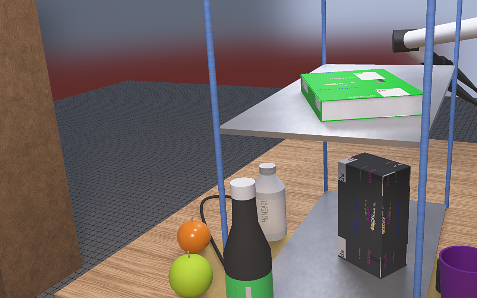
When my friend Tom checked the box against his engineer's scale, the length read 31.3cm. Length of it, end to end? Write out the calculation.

Real span = 31.3 cm (as stated)
There's nothing to calculate: the length is 31.3 cm.
